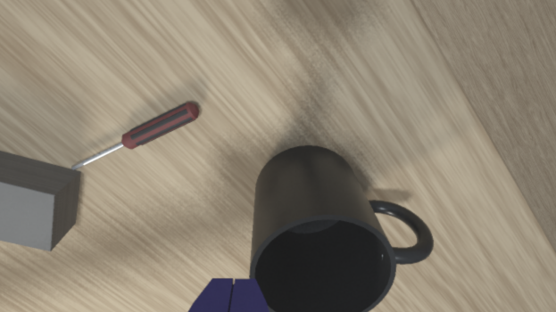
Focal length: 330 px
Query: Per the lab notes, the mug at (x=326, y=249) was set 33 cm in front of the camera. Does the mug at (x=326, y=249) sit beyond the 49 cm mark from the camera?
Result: Nope.
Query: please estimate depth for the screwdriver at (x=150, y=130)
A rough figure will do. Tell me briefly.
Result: 29 cm.
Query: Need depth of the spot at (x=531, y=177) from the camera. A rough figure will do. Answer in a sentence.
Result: It's 137 cm away.
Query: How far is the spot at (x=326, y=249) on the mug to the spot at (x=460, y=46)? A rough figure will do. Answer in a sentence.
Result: I get 110 cm.
